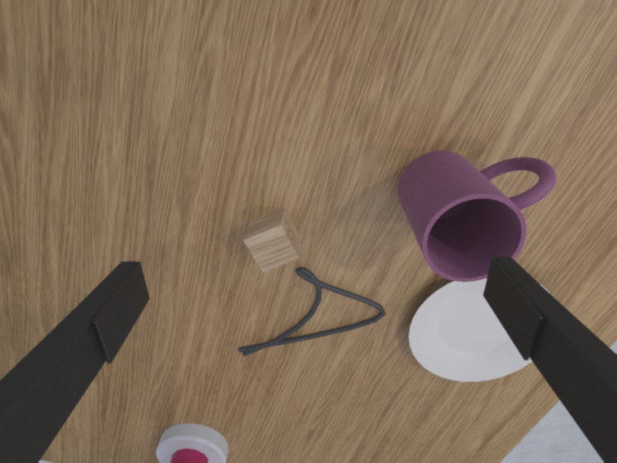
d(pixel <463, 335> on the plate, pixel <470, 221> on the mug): 15 centimetres
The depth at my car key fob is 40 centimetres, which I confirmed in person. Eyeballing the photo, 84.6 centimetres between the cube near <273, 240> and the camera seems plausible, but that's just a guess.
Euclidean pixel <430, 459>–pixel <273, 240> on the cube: 40.3 centimetres
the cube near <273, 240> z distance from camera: 31.9 centimetres
